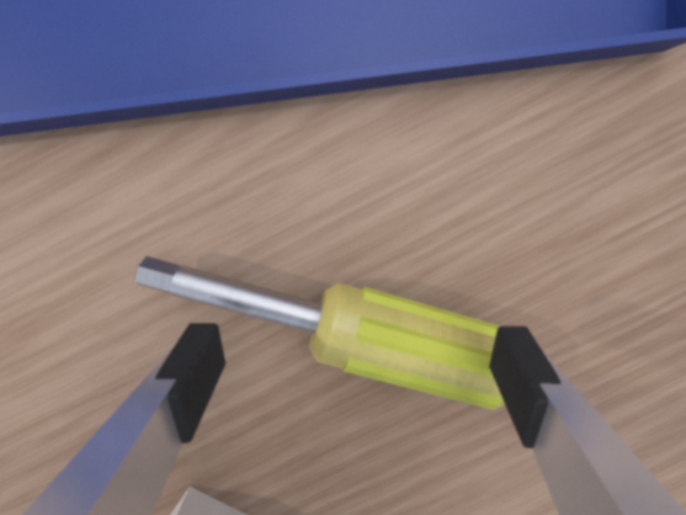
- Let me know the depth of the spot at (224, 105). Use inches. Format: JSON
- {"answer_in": 4.1}
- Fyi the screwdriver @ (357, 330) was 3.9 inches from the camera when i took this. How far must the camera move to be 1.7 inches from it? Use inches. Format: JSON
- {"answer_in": 2.2}
